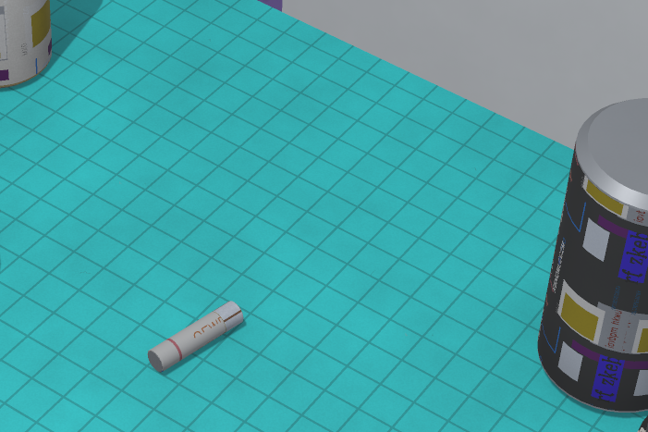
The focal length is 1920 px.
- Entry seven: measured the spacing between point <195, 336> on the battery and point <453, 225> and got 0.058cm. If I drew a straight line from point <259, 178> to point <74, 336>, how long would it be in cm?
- 12.6cm
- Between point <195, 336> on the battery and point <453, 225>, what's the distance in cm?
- 0.058cm can't be right. It looks like about 14cm.
